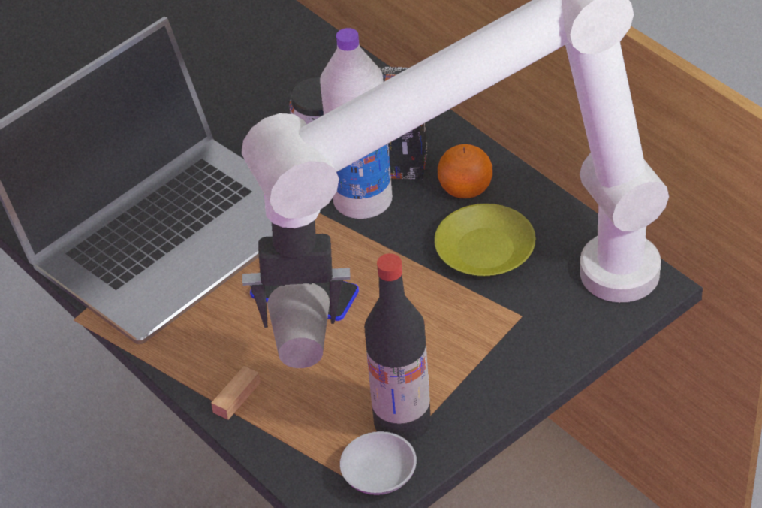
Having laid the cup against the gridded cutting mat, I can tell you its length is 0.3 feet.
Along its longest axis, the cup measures 0.3 feet.
